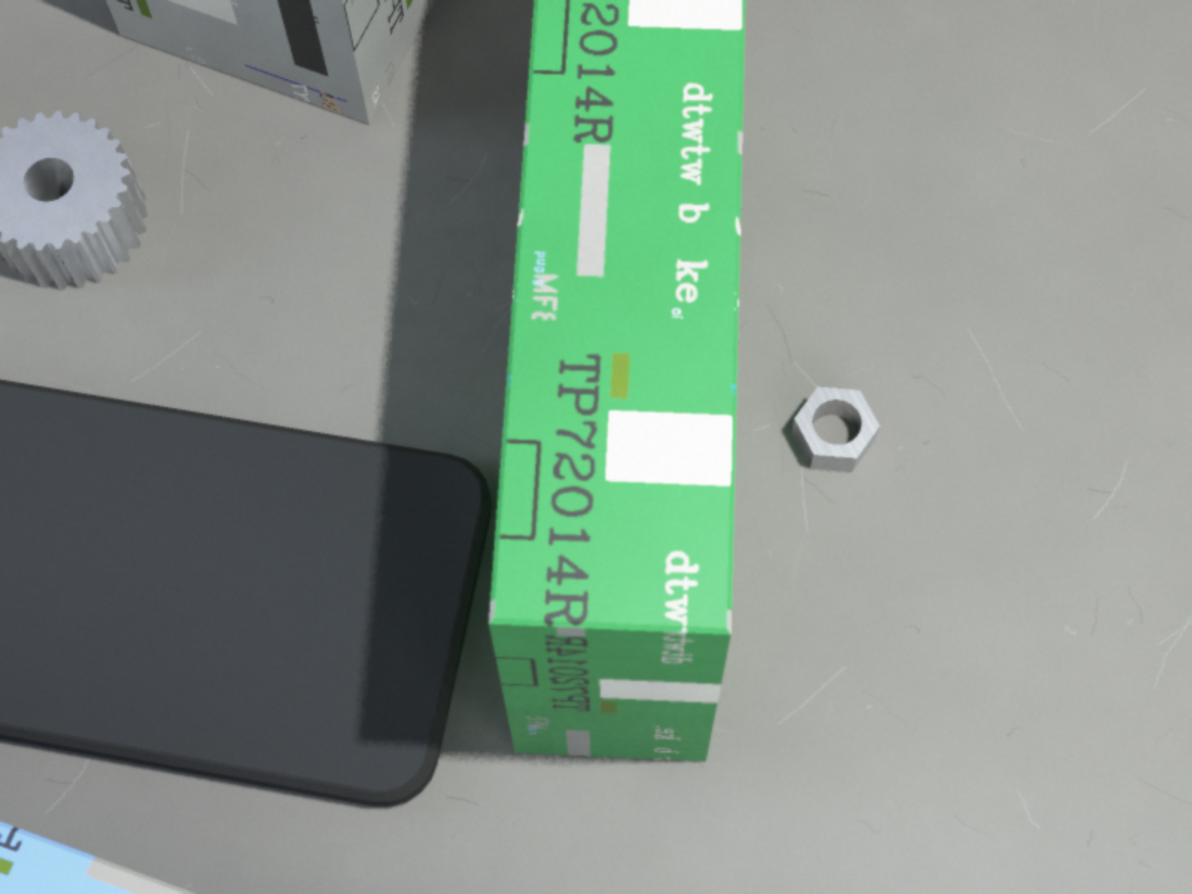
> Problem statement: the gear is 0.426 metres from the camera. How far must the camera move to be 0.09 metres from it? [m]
Going by the figure you gave, it's 0.336 metres.
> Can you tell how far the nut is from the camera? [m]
0.421 metres from the camera.
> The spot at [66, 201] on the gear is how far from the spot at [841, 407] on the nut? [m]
I get 0.178 metres.
